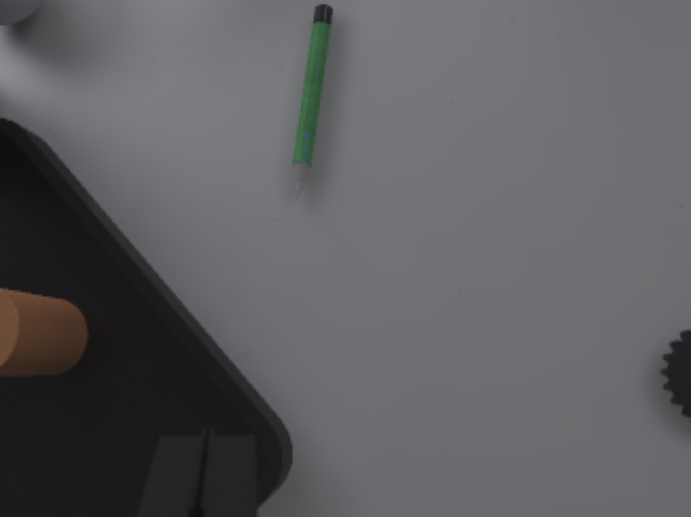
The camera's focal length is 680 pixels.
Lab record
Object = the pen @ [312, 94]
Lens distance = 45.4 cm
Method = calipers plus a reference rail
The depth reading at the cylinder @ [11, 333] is 37.9 cm.
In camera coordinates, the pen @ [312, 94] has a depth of 45.4 cm.
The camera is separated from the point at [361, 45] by 46.8 cm.
